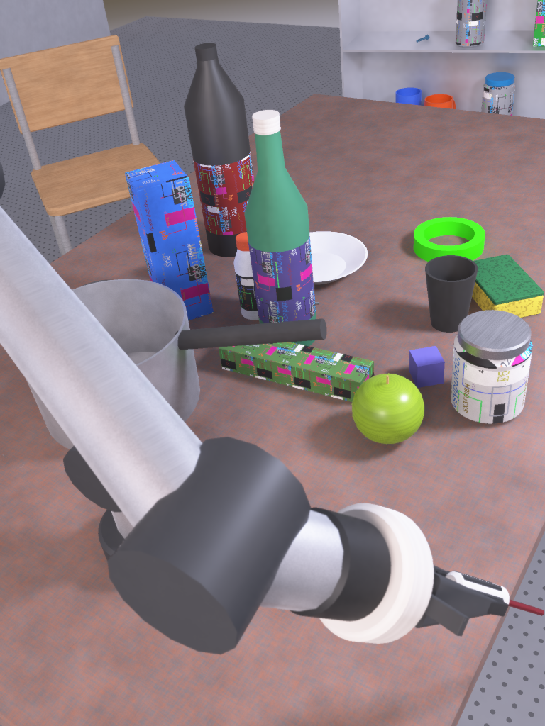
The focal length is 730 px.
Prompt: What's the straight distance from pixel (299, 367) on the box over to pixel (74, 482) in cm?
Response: 32.4

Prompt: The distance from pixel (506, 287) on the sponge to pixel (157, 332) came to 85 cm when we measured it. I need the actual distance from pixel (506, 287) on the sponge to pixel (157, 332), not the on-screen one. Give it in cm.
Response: 85

